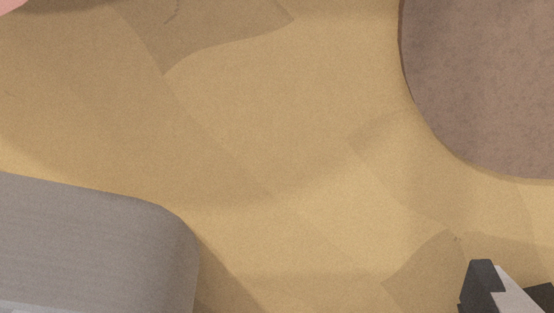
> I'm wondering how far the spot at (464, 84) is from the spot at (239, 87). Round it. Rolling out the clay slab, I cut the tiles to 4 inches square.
About 2 inches
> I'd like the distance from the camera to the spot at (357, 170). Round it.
About 5 inches
